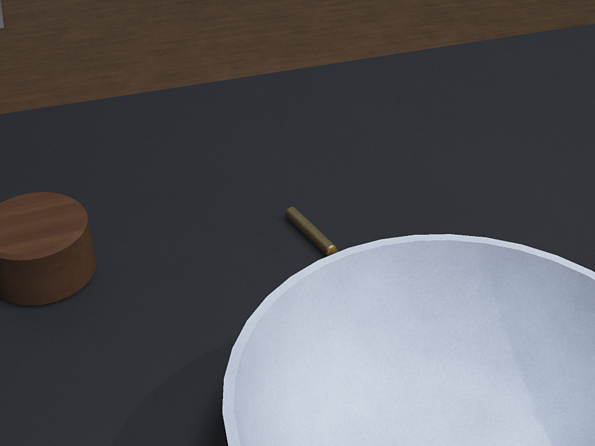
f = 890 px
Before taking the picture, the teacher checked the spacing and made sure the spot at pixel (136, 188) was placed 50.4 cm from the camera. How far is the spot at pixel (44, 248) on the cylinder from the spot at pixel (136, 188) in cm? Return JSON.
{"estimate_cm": 10}
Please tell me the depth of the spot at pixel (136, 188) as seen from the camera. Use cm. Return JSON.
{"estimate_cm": 50.4}
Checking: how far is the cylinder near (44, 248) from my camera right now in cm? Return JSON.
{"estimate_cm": 41.3}
